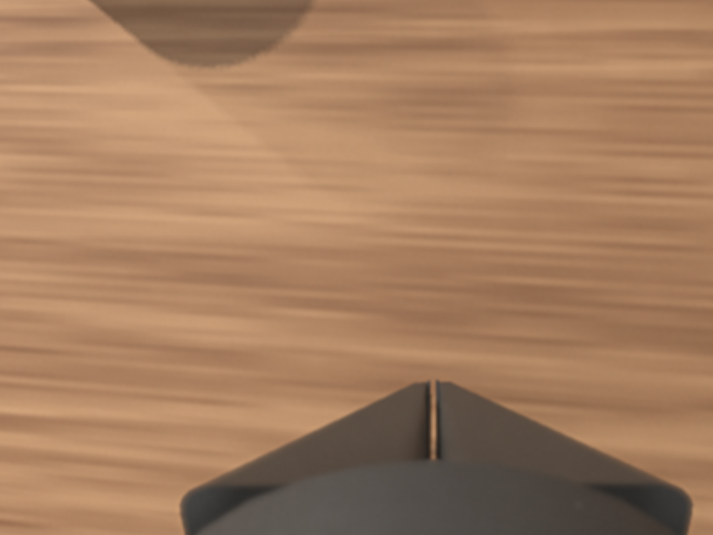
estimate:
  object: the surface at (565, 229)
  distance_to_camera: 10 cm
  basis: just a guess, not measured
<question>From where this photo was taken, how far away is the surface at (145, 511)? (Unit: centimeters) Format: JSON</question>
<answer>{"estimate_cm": 11.7}</answer>
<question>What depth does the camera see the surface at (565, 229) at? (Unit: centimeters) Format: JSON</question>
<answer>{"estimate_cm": 10.7}</answer>
